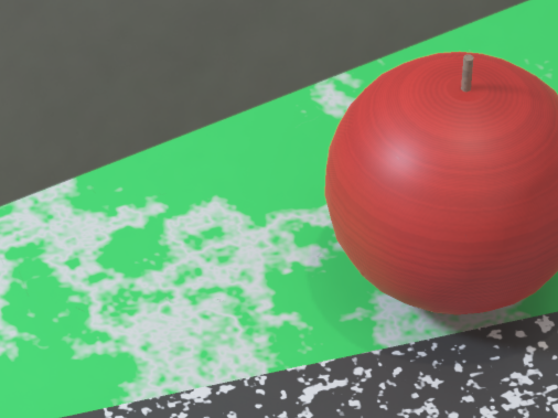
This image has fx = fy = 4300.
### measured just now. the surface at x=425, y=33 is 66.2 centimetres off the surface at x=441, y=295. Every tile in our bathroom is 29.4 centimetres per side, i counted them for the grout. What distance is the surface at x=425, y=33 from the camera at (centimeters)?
172.3 centimetres

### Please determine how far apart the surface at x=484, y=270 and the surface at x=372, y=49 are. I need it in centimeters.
65.5 centimetres

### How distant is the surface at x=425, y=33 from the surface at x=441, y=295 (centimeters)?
66.2 centimetres

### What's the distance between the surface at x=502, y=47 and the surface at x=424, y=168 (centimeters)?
13.1 centimetres

